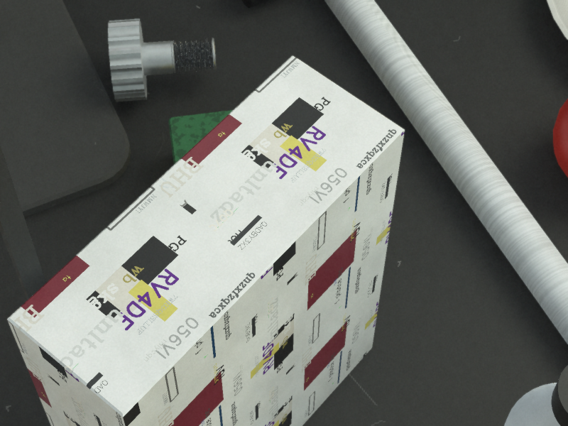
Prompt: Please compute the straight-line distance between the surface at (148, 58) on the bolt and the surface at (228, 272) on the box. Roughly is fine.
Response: 30 cm

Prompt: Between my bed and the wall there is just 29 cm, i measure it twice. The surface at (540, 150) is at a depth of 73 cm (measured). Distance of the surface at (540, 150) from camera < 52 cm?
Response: No

